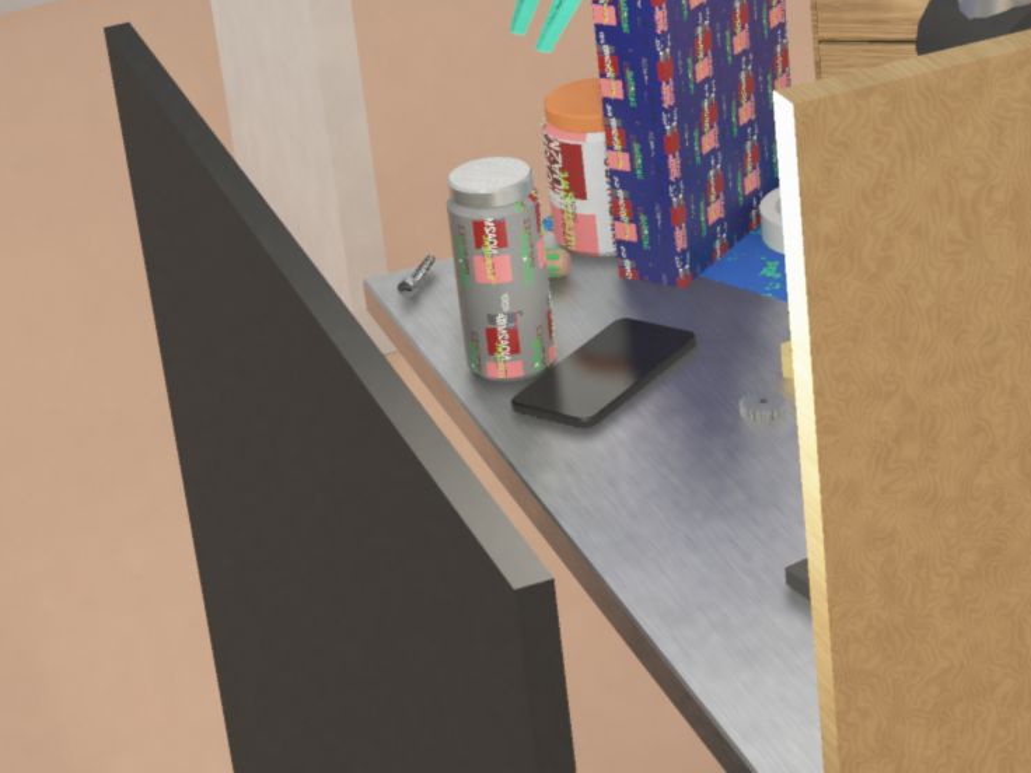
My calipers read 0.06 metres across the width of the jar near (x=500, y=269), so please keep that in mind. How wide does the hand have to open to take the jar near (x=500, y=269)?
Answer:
0.06 metres wide.
